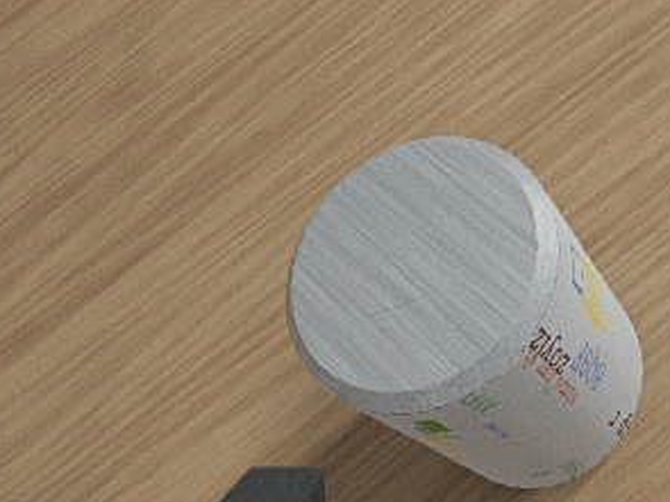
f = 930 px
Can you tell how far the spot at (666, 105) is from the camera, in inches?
13.2
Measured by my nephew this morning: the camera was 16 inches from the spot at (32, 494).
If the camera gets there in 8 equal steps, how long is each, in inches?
2
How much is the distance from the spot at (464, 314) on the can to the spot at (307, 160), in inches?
7.9
